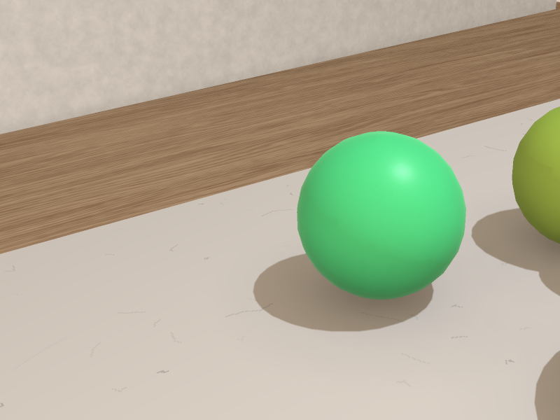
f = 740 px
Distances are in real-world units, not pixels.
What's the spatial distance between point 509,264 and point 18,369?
approximately 175 millimetres
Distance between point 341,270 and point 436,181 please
approximately 41 millimetres
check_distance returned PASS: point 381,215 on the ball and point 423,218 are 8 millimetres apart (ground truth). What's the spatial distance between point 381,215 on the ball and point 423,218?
8 millimetres
